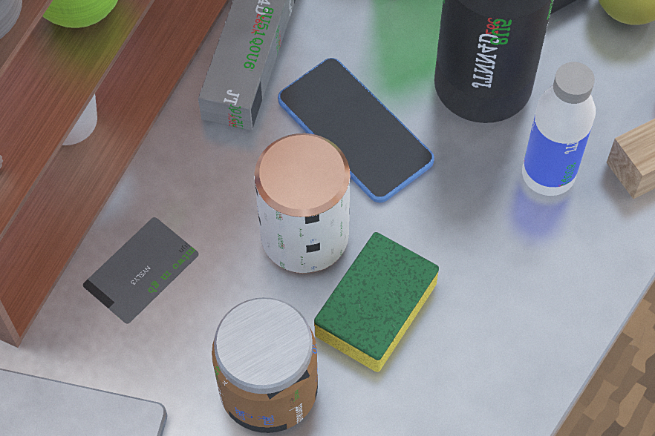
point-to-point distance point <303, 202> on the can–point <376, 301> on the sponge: 11 cm
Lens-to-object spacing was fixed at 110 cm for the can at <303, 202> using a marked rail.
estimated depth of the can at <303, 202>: 110 cm
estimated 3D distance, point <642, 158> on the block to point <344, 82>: 28 cm
